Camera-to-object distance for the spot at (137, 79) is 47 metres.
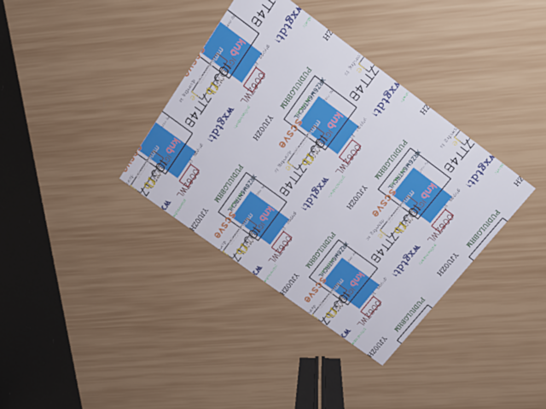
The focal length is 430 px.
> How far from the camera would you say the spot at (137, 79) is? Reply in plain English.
I think there's been a mix-up: it looks like 0.376 metres, not 47 metres.
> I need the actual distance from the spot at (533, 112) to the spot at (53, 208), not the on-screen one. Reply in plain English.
Looks like 0.429 metres.
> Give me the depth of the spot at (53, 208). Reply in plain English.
The spot at (53, 208) sits about 0.408 metres away.
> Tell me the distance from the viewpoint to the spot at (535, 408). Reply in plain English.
It's 0.382 metres away.
